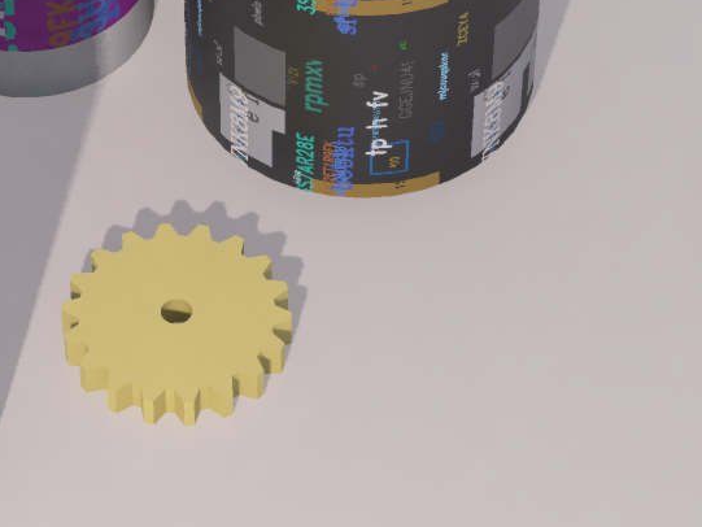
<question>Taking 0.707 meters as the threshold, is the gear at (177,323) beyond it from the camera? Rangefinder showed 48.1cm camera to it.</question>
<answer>no</answer>
